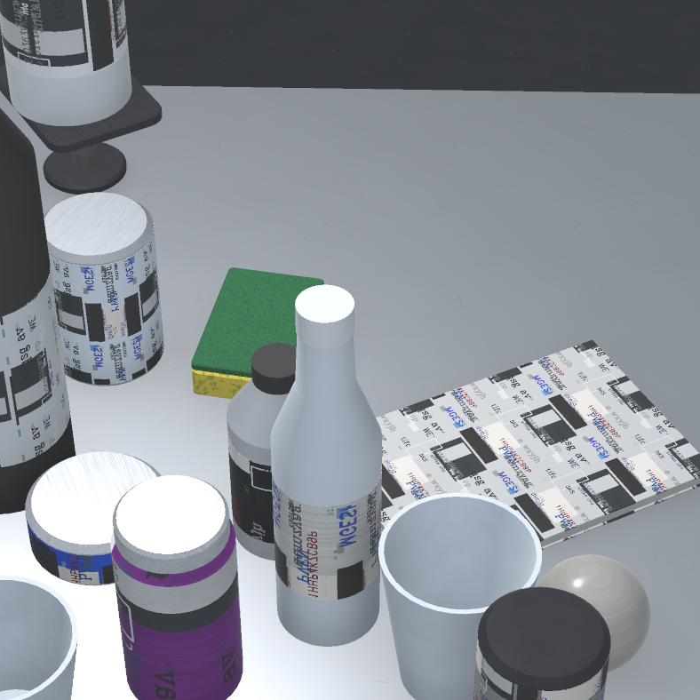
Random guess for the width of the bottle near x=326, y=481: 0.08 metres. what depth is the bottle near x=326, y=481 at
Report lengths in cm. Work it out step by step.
Physical size ≈ 5.8 cm
Edges: (272, 465), (381, 465)
Size in the image = 381 - 272 = 109 px
Focal length ≈ 1880 px
Depth = focal length * physical size / size in the image = 1880 * 5.8 / 109 = 100.0 cm
